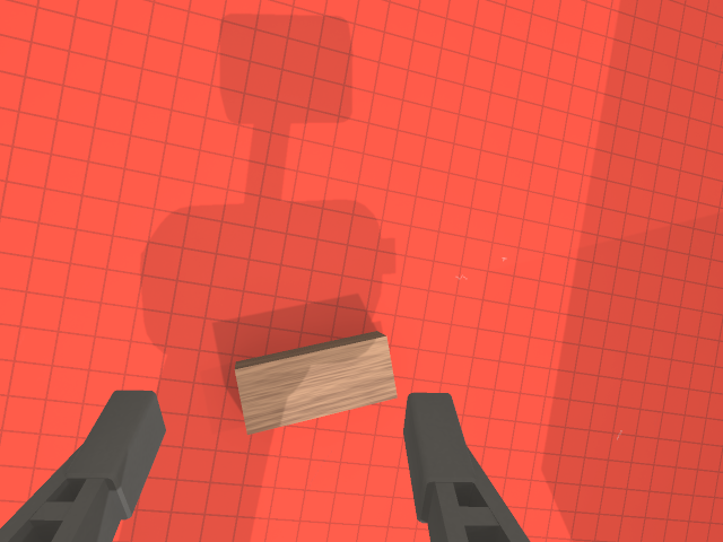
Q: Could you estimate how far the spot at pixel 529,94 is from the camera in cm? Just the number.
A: 22.7
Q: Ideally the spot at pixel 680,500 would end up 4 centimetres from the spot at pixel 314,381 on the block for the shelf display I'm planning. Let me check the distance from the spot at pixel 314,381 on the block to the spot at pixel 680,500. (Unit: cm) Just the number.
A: 22
